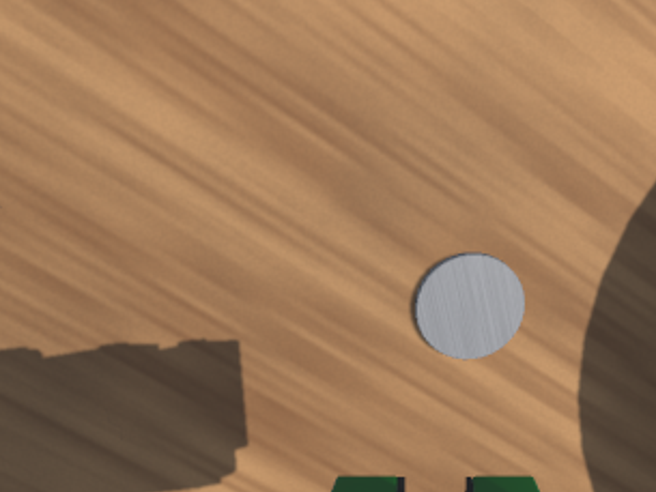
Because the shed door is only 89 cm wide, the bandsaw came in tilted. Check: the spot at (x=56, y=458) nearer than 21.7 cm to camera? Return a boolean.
True
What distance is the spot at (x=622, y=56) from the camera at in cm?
About 16.6 cm.
